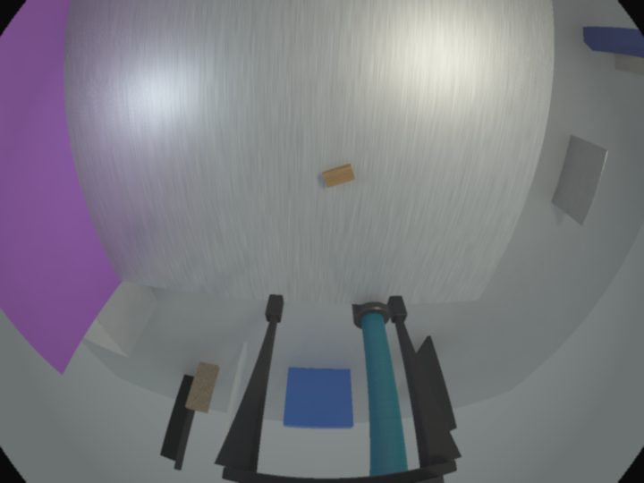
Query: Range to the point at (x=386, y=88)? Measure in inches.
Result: It's about 11.3 inches away.
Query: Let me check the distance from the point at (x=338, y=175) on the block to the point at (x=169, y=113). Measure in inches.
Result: approx 12.1 inches
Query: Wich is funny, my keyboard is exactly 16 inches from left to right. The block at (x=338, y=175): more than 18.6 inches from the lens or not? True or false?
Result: False.
